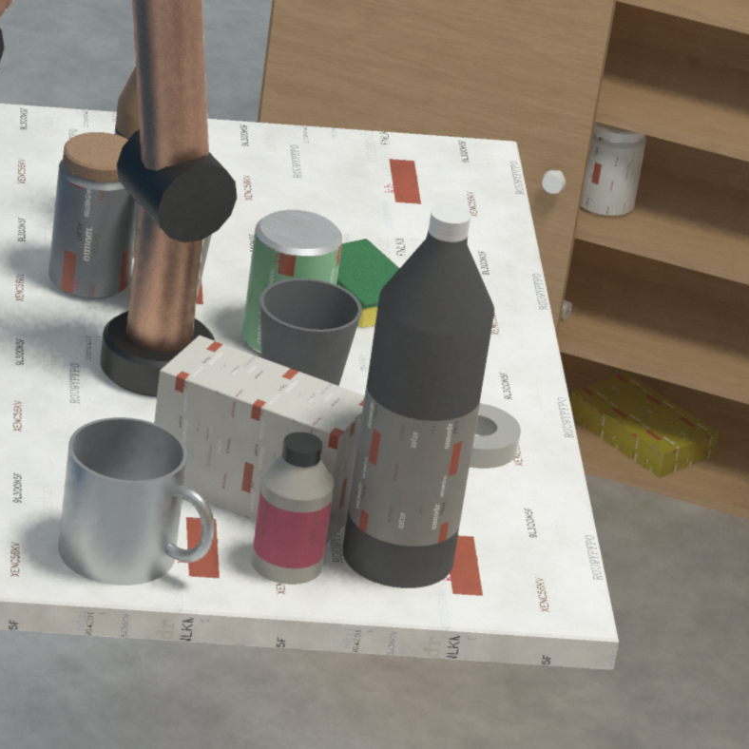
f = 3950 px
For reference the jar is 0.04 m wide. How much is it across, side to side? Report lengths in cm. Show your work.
Real span ≈ 4.0 cm, as given
Answer: 4.0 cm
